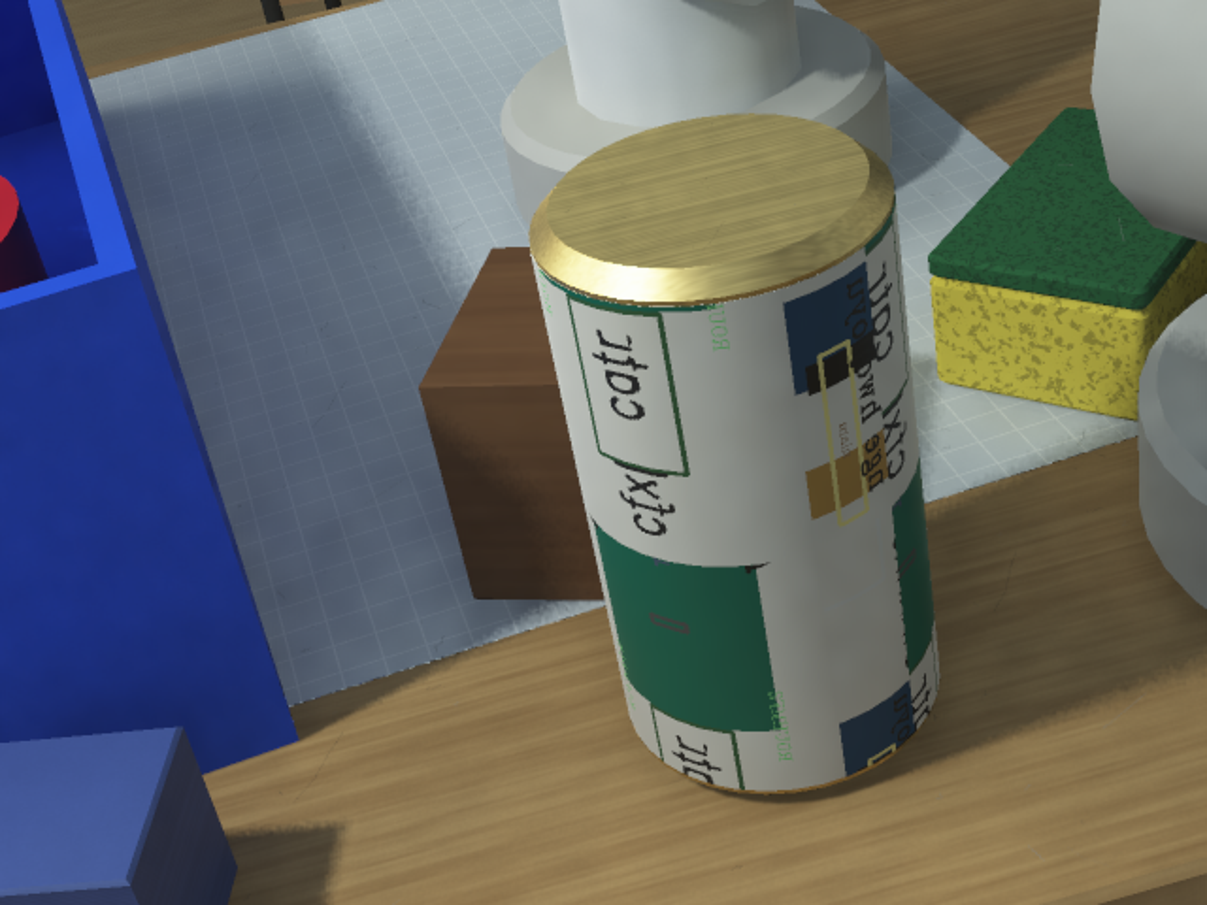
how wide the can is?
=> 6.4 cm
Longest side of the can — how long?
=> 13.2 cm
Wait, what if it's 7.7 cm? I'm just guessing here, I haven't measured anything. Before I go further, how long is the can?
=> 13.2 cm
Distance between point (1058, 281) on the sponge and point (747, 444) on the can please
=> 15.4 cm
